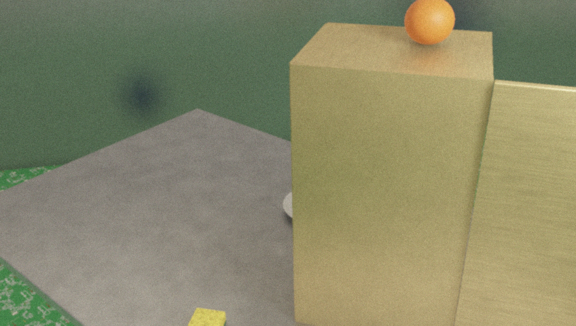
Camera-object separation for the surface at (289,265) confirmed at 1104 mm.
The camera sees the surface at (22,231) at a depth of 1224 mm.
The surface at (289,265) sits 1104 mm from the camera.
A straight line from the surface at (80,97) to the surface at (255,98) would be 926 mm long.
